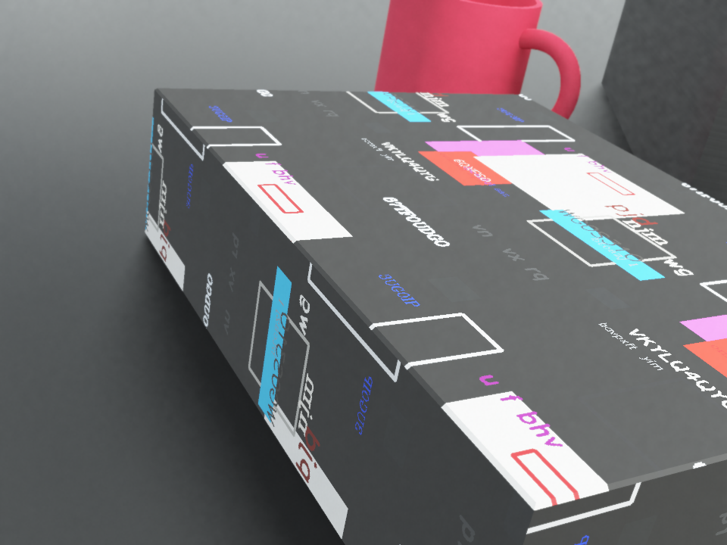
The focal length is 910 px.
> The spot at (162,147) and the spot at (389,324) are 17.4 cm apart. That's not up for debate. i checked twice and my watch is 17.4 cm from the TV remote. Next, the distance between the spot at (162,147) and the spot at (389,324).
17.4 cm
